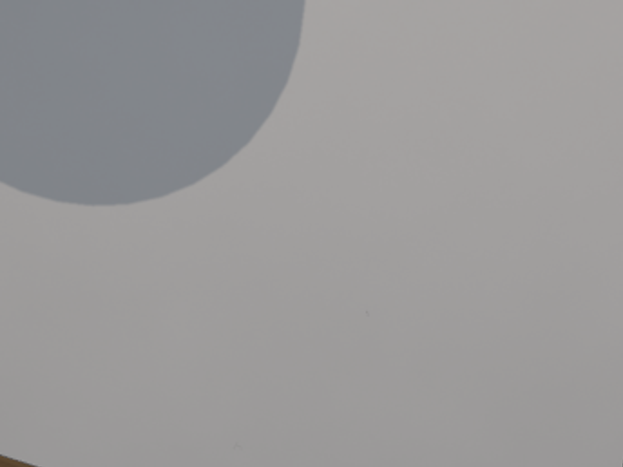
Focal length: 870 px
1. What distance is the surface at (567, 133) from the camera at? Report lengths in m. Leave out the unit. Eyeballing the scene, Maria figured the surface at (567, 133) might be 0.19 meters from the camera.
0.179
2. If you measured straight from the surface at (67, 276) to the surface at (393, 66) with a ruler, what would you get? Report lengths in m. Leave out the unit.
0.082
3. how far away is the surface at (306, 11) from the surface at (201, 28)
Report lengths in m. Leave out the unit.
0.02
